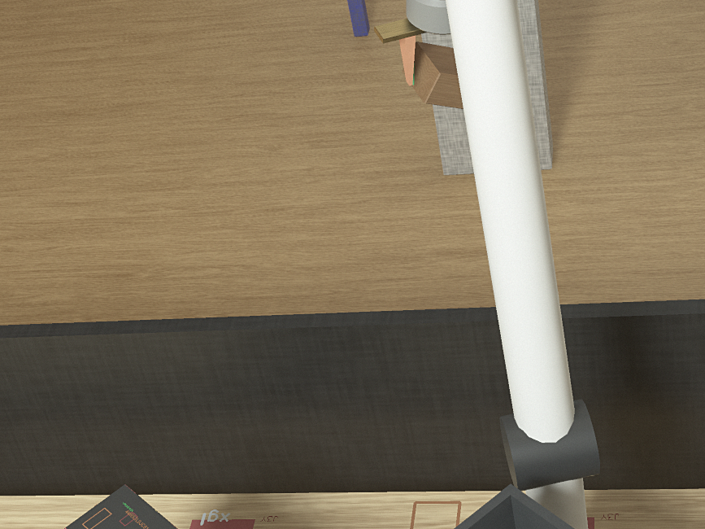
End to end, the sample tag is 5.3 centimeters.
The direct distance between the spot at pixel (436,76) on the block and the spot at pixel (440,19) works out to 6.8 centimeters.
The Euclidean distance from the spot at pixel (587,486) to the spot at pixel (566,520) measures 30.4 centimeters.
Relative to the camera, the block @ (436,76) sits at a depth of 138.1 centimeters.
